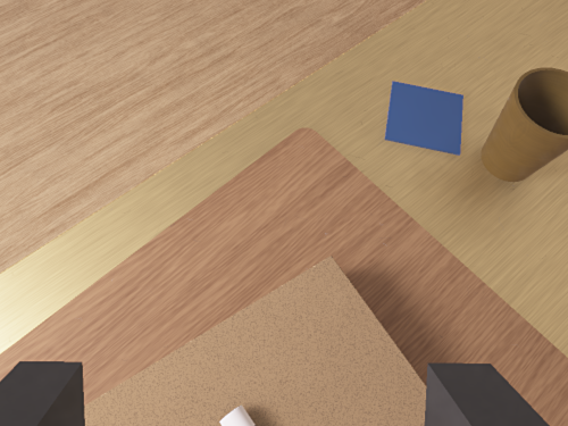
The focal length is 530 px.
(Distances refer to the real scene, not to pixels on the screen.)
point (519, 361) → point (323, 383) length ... 18 cm.
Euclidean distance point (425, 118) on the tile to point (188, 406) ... 37 cm.
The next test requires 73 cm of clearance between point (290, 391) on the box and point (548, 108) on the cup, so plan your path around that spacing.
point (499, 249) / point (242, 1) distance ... 117 cm.
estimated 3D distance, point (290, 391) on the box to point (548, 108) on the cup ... 36 cm.
